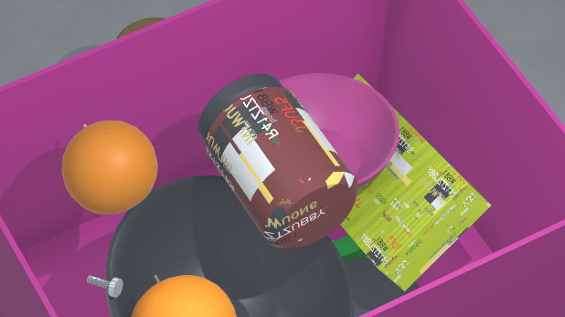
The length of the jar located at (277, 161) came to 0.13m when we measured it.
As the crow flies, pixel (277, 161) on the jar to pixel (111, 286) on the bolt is 0.15m.
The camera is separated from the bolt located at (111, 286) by 1.24m.
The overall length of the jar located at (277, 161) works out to 0.13m.
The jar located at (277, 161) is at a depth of 1.23m.
